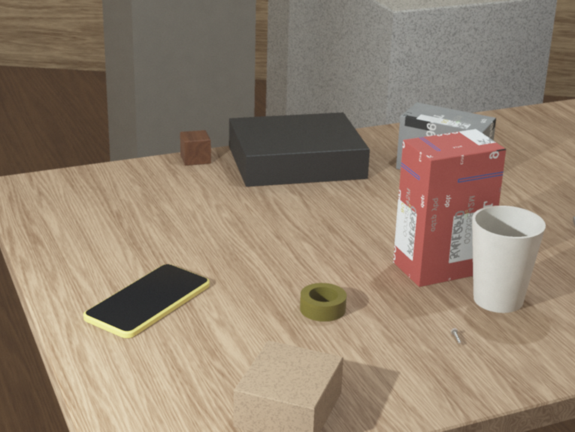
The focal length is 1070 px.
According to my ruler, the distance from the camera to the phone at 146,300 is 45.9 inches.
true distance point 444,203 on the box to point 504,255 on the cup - 3.7 inches
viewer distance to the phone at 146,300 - 45.9 inches
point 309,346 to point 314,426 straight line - 6.4 inches
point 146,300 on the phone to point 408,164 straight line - 12.9 inches
